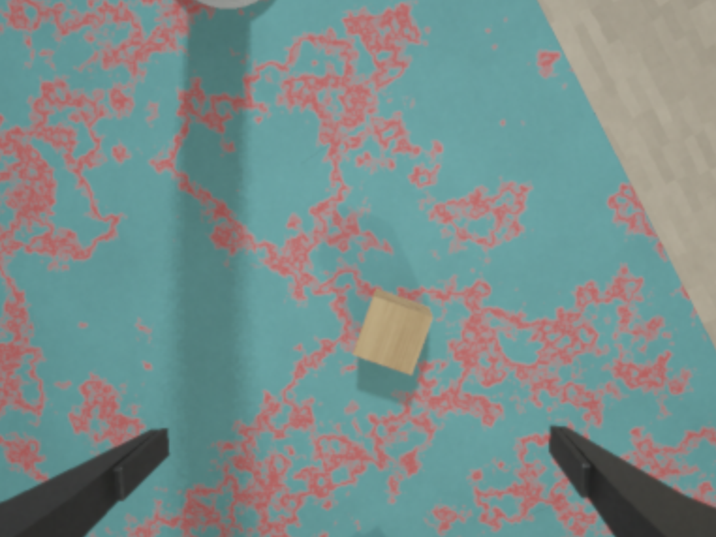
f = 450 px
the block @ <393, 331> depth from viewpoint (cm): 29.7
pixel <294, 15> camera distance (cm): 32.9
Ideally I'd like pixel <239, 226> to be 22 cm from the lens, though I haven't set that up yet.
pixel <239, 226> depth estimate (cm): 34.5
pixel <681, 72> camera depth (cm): 102.7
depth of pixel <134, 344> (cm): 36
